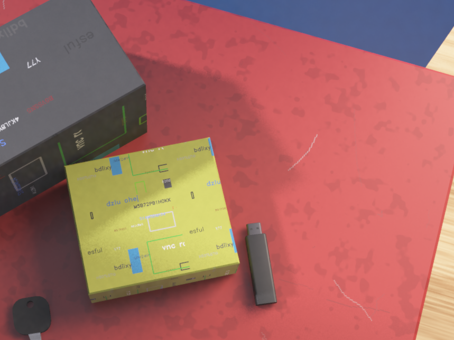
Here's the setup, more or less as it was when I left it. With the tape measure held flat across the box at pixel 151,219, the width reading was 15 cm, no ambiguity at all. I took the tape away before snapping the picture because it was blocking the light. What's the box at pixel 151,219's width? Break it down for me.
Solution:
True span ≈ 15.0 cm (given)
There's nothing to calculate: the width is 15.0 cm.
